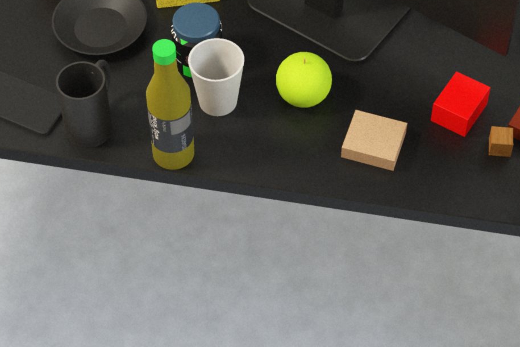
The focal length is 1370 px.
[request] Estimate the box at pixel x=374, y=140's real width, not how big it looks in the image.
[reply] Approximately 0.08 m.
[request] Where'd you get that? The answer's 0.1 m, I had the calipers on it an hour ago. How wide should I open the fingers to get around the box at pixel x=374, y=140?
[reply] That's given as 0.1 m.
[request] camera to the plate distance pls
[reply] Depth: 2.7 m.
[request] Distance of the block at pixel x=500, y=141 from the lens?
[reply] The camera is 2.47 m from the block at pixel x=500, y=141.
